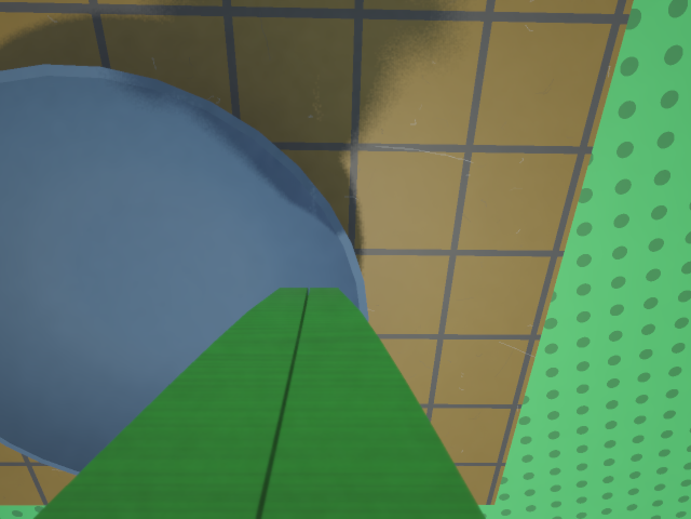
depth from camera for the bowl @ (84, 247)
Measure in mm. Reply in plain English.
It's 183mm away.

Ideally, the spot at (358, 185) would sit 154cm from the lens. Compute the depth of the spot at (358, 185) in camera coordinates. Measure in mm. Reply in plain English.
It's roughly 179mm from the lens.

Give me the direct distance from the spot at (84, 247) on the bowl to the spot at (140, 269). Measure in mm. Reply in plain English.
They're about 25mm apart.

